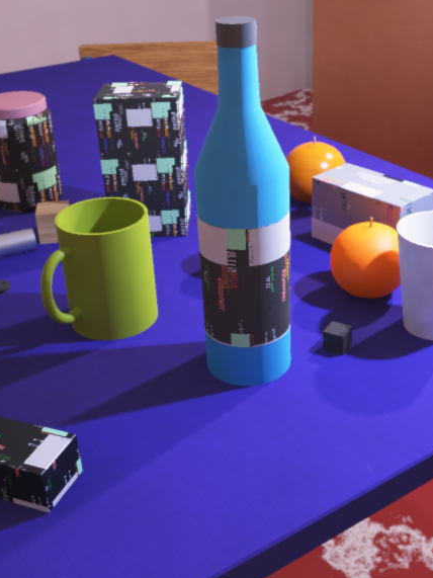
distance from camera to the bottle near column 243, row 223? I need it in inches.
23.9 in
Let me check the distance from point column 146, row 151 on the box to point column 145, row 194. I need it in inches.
2.1 in
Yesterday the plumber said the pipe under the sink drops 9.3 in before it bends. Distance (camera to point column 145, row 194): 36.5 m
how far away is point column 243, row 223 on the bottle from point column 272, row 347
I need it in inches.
4.8 in
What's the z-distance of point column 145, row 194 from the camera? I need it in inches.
That 36.5 m doesn't fit this picture. I'd estimate 36.5 in.
